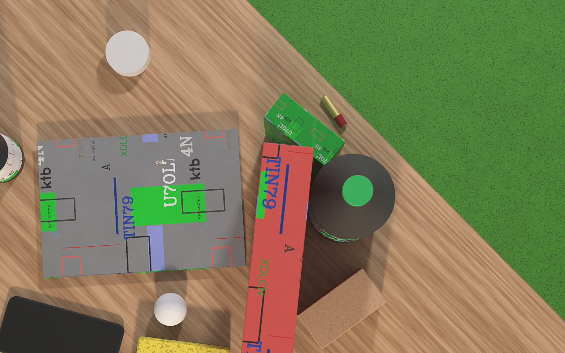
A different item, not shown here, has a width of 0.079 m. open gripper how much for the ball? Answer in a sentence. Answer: I'd put it at 0.04 m.
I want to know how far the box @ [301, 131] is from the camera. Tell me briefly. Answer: Around 1.34 m.
